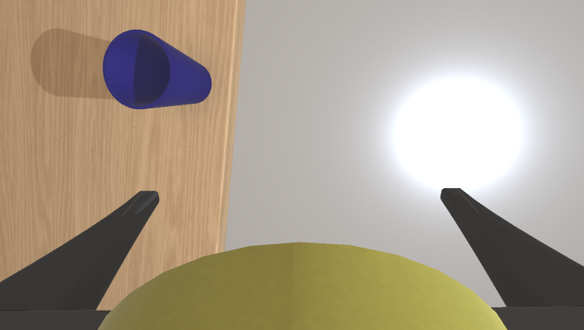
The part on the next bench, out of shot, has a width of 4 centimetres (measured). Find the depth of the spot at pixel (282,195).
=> 127.9 centimetres
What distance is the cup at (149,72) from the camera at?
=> 38.2 centimetres
